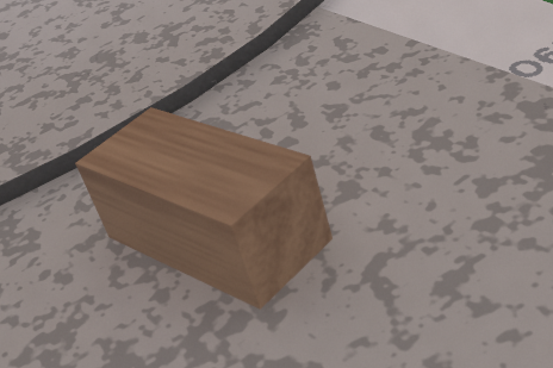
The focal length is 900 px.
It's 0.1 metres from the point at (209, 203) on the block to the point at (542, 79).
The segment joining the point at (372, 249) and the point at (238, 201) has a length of 0.033 metres.
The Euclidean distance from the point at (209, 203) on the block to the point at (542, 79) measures 0.1 metres.
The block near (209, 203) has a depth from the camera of 0.182 metres.
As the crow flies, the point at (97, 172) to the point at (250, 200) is 0.043 metres.
